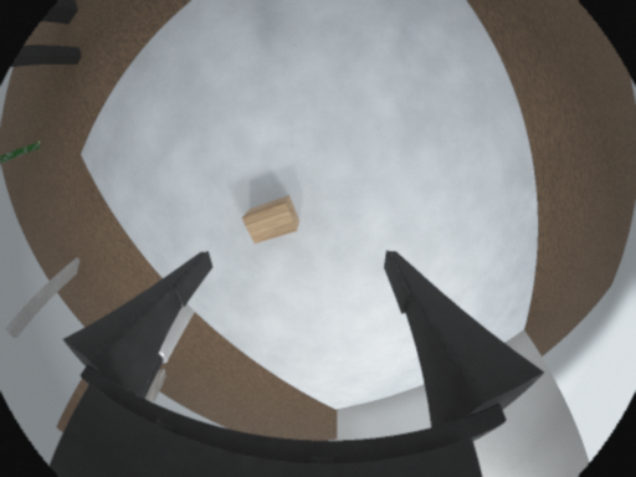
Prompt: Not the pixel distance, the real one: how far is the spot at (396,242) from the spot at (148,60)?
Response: 13.3 inches

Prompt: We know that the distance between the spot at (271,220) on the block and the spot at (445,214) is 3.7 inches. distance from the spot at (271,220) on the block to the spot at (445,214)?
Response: 3.7 inches

